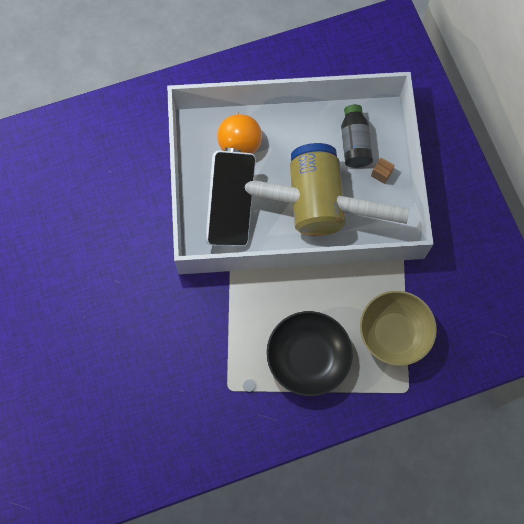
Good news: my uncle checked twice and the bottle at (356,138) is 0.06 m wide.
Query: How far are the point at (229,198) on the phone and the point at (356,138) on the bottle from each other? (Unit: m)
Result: roughly 0.32 m
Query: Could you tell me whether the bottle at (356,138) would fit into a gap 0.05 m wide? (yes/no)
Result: no
